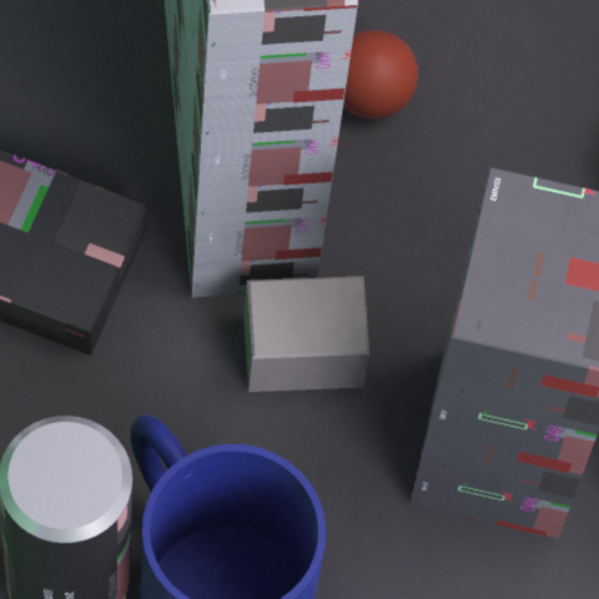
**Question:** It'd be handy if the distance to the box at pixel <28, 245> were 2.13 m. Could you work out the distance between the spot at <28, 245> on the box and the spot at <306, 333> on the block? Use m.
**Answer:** 0.13

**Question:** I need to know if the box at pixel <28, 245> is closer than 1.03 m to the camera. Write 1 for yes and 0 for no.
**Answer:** 0

